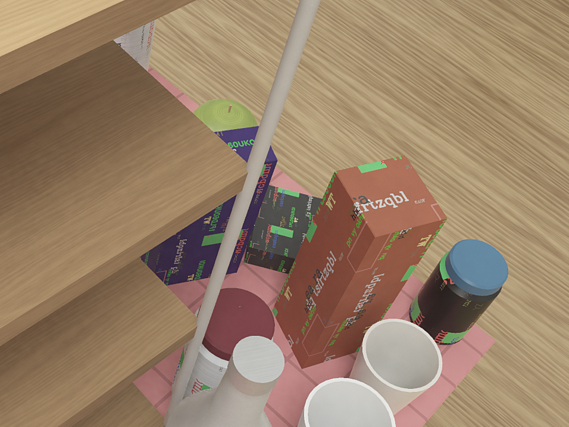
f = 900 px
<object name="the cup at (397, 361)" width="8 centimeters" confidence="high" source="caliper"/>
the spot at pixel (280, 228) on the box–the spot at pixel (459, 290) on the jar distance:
21 centimeters
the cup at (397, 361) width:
8 centimeters
